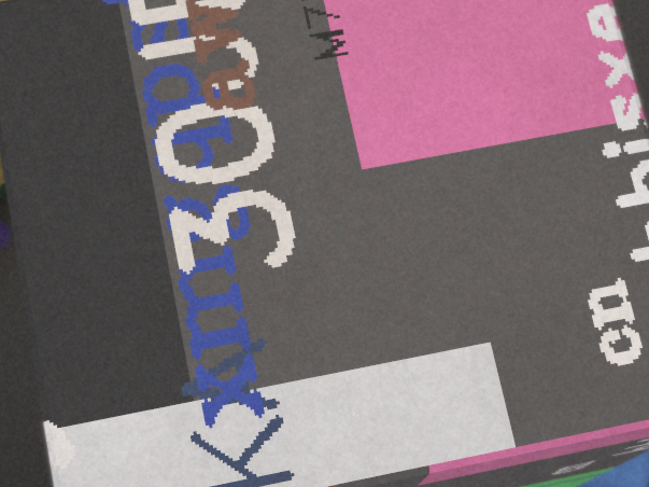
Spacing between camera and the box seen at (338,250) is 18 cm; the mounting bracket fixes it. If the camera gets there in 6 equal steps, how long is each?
3 cm
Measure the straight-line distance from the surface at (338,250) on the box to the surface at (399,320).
1.2 cm
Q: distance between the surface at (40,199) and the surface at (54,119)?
1.1 cm
